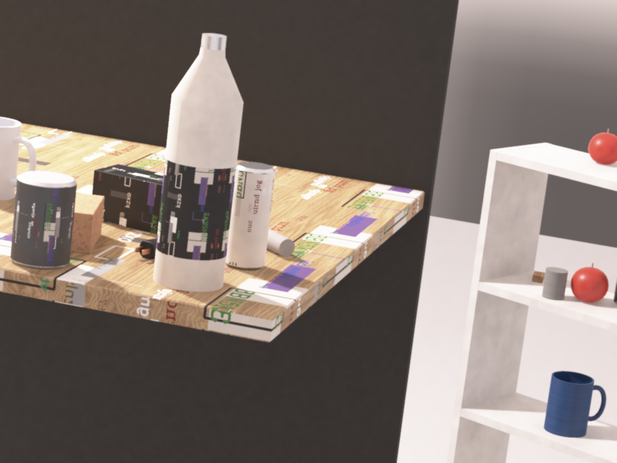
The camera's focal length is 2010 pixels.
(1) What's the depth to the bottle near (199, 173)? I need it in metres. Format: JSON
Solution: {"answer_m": 2.43}
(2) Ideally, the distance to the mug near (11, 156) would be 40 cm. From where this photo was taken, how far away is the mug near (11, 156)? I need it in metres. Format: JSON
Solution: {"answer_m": 2.82}
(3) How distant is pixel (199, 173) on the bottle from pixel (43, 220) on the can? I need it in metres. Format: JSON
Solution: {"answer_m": 0.2}
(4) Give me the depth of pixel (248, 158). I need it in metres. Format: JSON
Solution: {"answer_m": 3.3}
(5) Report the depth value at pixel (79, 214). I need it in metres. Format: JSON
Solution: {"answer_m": 2.57}
